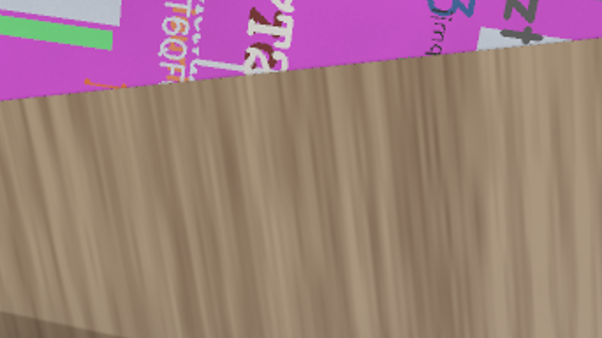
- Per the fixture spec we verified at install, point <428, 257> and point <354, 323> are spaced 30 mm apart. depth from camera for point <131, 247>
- Seen from the camera, point <131, 247> lies at a depth of 289 mm.
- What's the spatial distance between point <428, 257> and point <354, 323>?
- Taking depth into account, point <428, 257> and point <354, 323> are 30 mm apart.
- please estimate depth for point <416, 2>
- The camera sees point <416, 2> at a depth of 261 mm.
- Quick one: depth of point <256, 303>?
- The z-distance from the camera to point <256, 303> is 292 mm.
